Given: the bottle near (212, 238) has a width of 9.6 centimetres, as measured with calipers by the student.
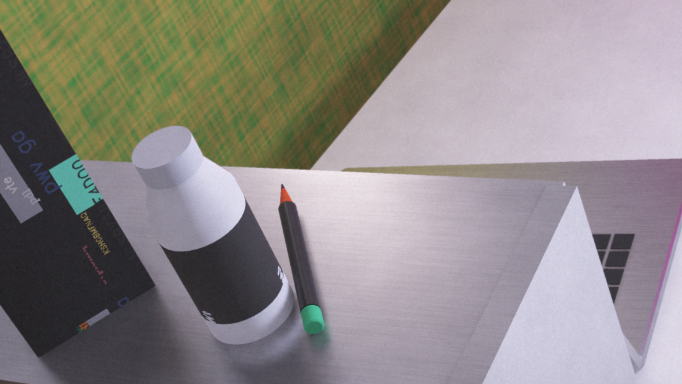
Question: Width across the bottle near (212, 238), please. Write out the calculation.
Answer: Physical span ≈ 9.6 cm (as stated)
There's nothing to calculate: the width is 9.6 cm.
